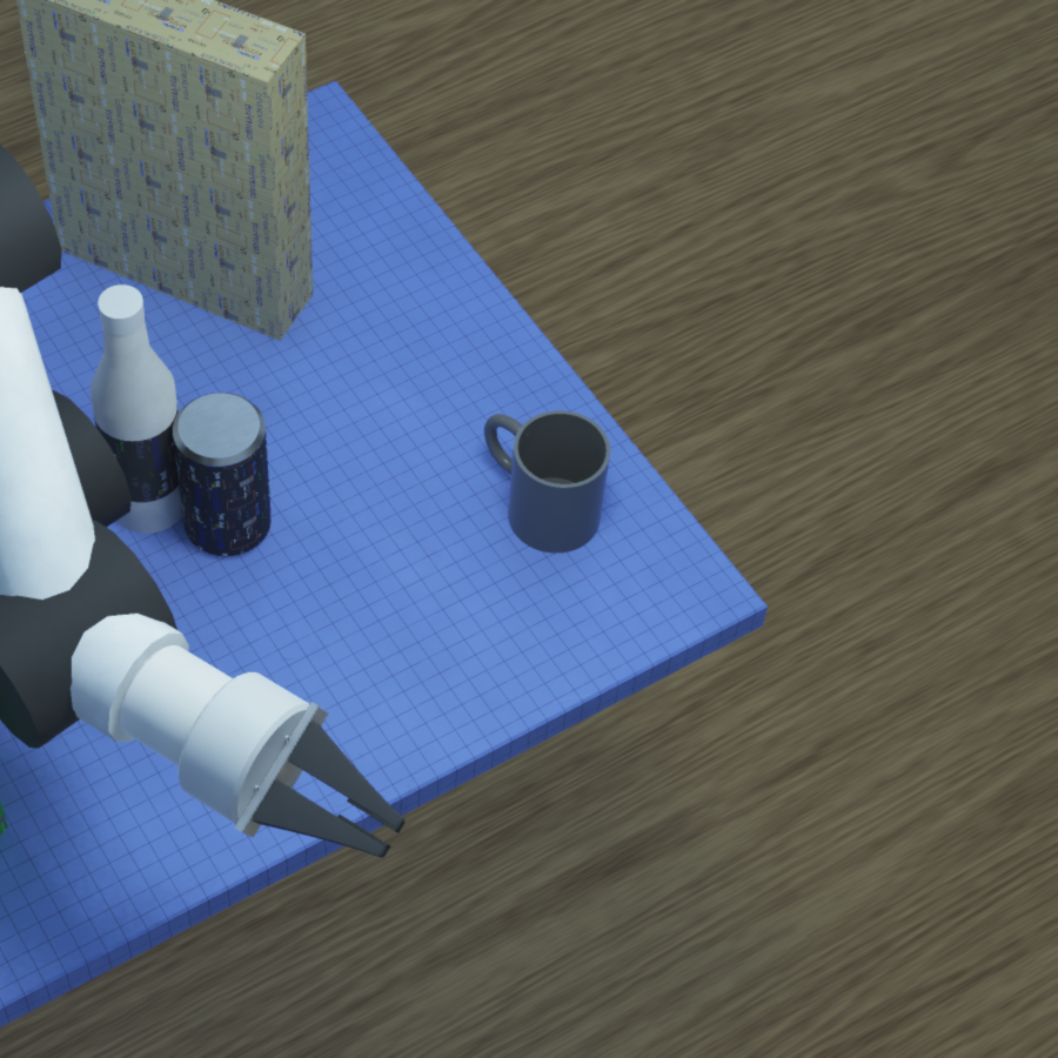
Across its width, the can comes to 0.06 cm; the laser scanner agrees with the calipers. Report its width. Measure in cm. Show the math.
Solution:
0.06 cm can't be right, so I'll go by the picture.
Distance from the camera ~ 157.9 cm
Opposite edges: (178, 477), (267, 472)
Size in the image = sqrt((267 - 178)**2 + (477 - 472)**2) = 89 px
Focal length ~ 2210 px
Real size = distance from the camera * size in the image / focal length = 157.9 * 89 / 2210 = 6.4 cm
